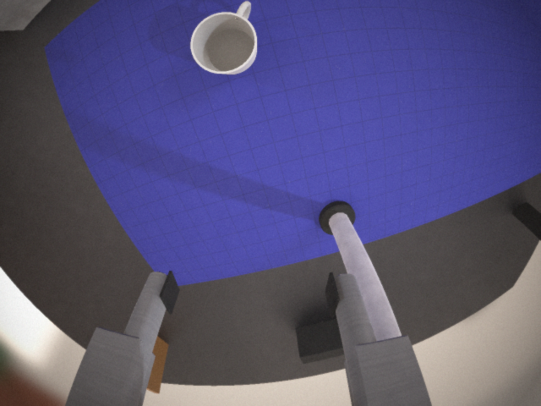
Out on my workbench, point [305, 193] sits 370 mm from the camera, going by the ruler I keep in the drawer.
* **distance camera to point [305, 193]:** 370 mm
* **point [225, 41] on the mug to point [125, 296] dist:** 1703 mm
